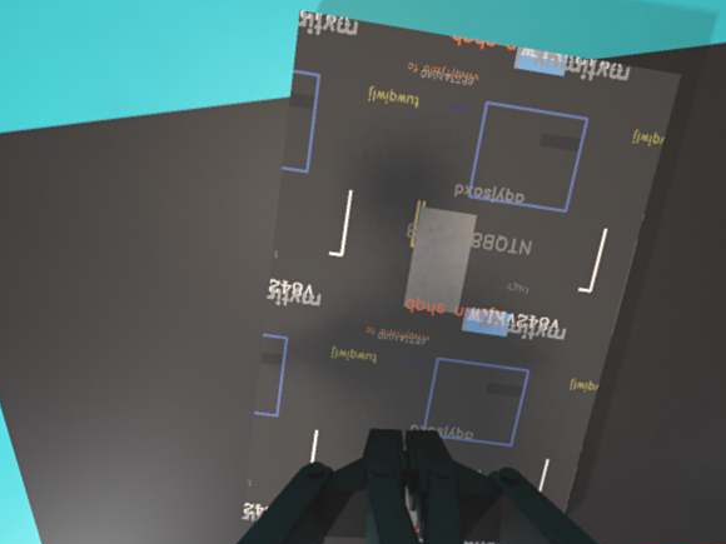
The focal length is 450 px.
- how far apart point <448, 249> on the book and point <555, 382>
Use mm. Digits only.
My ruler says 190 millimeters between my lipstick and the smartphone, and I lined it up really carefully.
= 87
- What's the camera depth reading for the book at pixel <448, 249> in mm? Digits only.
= 209
